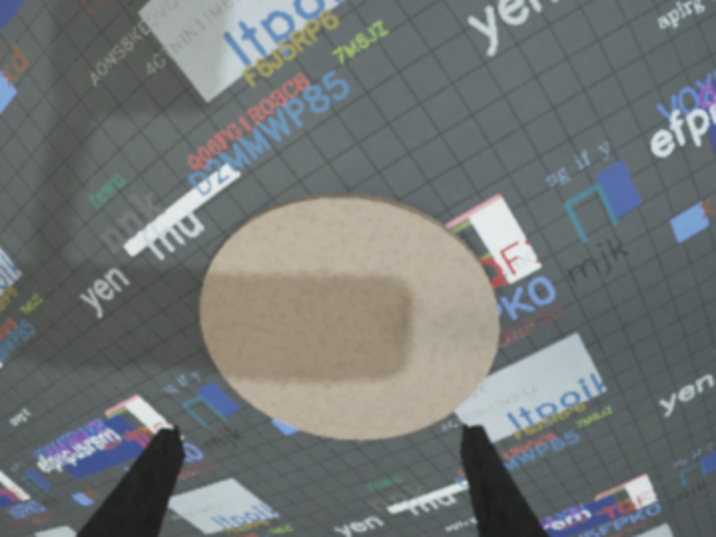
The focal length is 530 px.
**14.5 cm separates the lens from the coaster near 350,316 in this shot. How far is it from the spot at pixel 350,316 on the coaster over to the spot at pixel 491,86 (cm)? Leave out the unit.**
7.1

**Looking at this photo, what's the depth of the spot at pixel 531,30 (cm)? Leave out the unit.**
10.6

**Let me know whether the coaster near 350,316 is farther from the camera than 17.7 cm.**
no

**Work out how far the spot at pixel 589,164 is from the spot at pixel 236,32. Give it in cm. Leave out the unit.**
9.1

